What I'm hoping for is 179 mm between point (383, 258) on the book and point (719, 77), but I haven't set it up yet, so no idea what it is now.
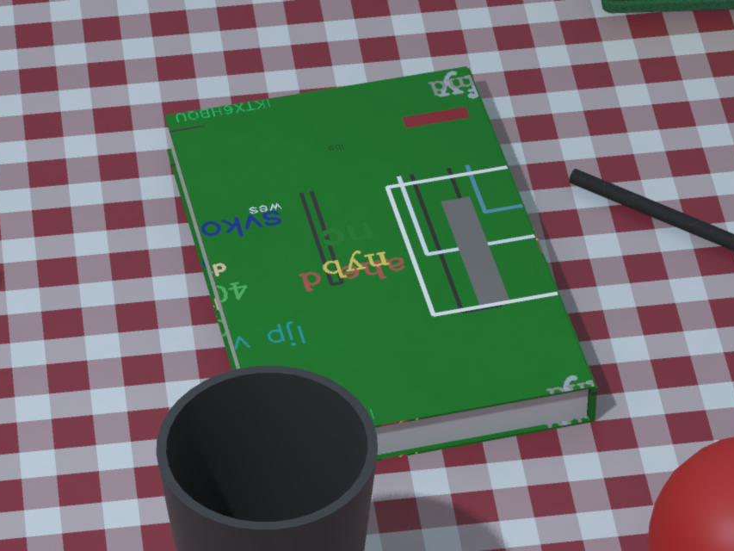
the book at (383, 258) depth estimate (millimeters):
1208
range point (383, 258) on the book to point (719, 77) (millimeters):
176
